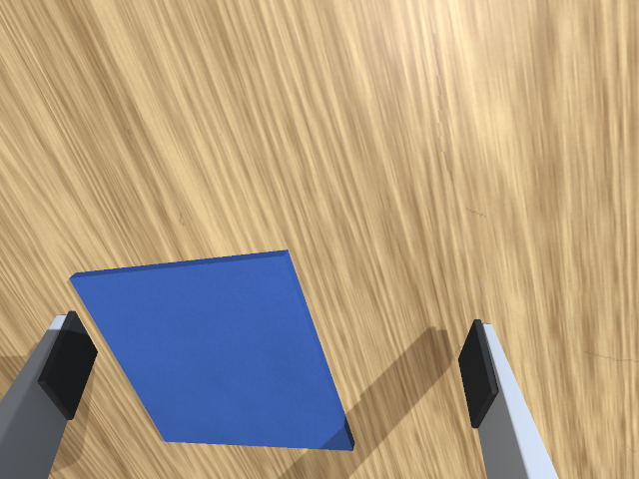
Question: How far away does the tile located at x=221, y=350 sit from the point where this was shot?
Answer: 15.5 cm, roughly.

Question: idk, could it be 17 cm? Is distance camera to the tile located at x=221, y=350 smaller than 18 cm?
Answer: Yes

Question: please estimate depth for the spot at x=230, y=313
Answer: It's about 14.6 cm away.

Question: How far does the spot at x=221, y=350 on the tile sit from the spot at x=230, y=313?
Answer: Just about 1.6 cm.

